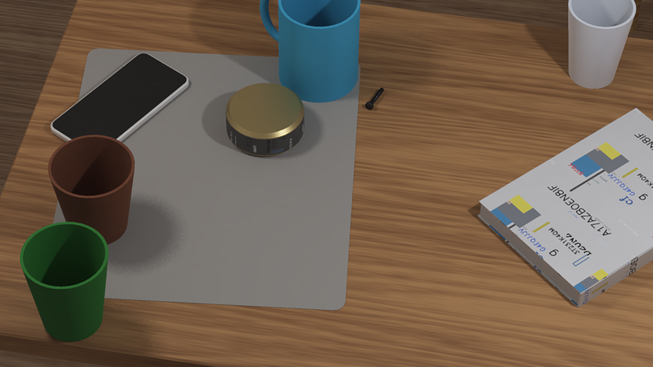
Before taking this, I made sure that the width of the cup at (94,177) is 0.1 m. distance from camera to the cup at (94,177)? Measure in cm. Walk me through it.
Real size = 10.0 cm (given)
Endpoints: (51, 183), (131, 193)
Size in pixels = √((131 − 51)² + (193 − 183)²) = 81 px
Focal length ≈ 1910 px
Depth = focal length × real size / size in pixels = 1910 × 10.0 / 81 = 235.8 cm
